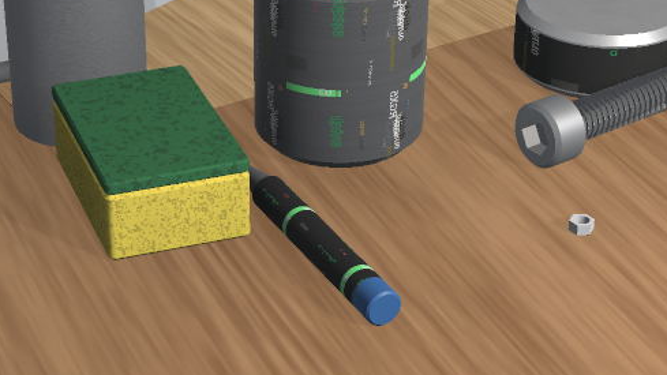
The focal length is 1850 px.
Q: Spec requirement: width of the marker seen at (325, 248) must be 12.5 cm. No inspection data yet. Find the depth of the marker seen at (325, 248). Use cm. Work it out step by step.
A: Actual span ≈ 1.5 cm
Edges: (306, 257), (332, 231)
Apparent span = √((332 − 306)² + (257 − 231)²) = 37 px
Depth = focal length × actual span ÷ apparent span = 1850 × 1.5 ÷ 37 = 75.0 cm
